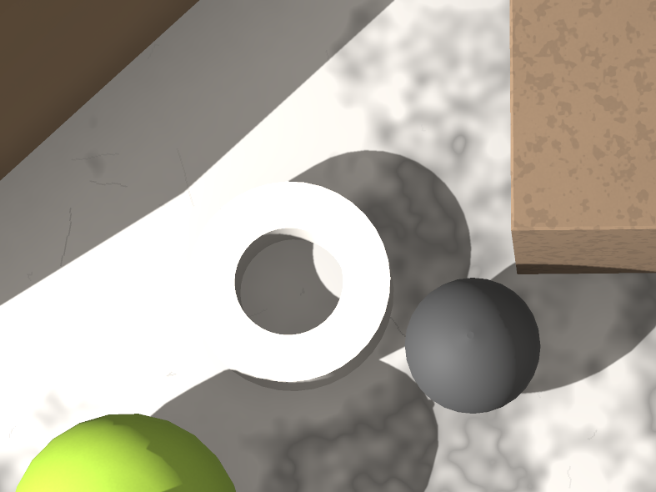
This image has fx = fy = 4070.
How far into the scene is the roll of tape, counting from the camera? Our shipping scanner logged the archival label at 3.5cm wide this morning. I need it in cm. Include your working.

True size ≈ 6.0 cm
Edges: (200, 331), (381, 241)
Apparent size = √((381 − 200)² + (331 − 241)²) = 202 px
Depth = focal length × true size / apparent size = 4070 × 6.0 / 202 = 120.9 cm
